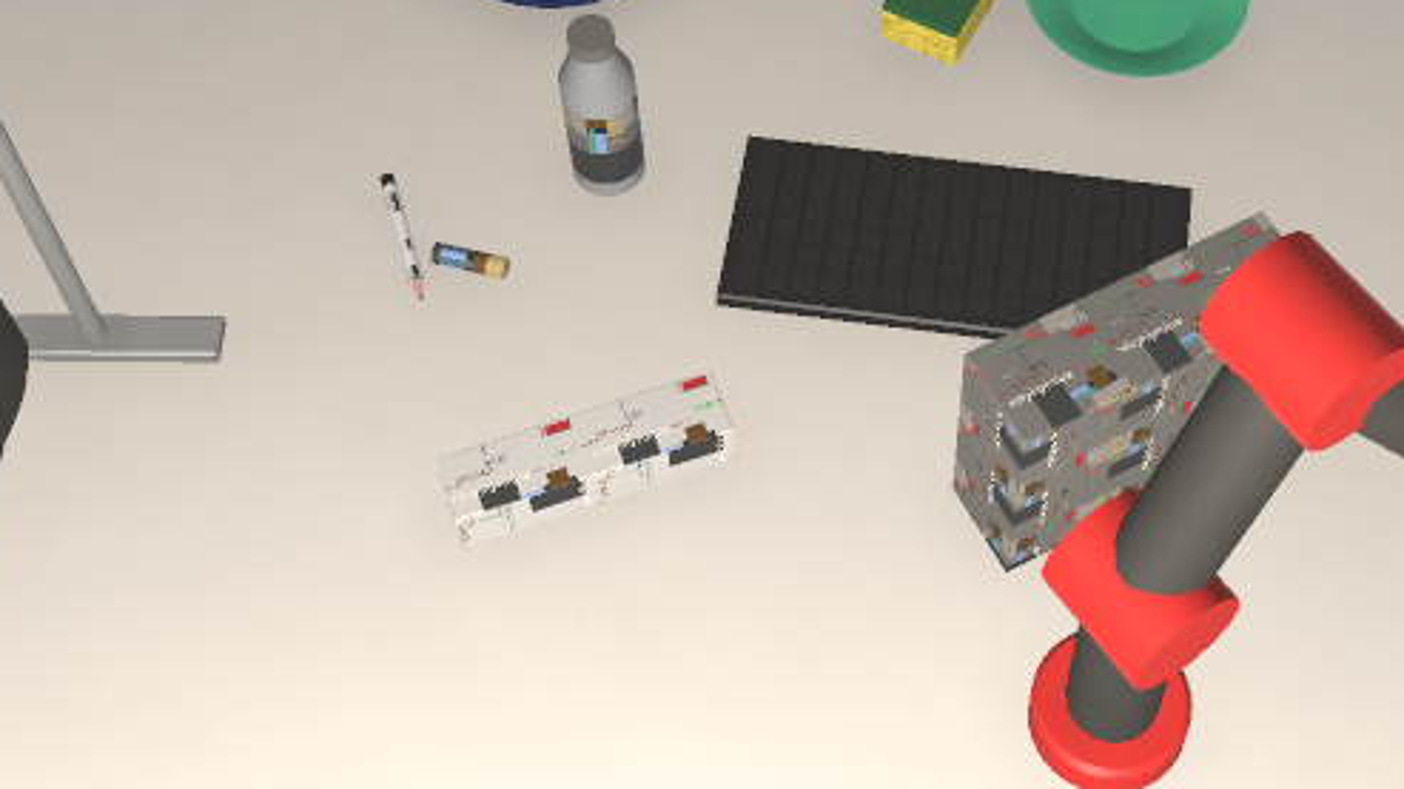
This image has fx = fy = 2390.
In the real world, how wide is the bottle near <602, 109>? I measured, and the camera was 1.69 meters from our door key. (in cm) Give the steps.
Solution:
Depth ≈ 153.4 cm
Endpoints: (565, 109), (635, 100)
Span in the image = √((635 - 565)² + (109 - 100)²) = 71 px
Physical span = depth × span in the image / focal length = 153.4 × 71 / 2390 = 4.6 cm
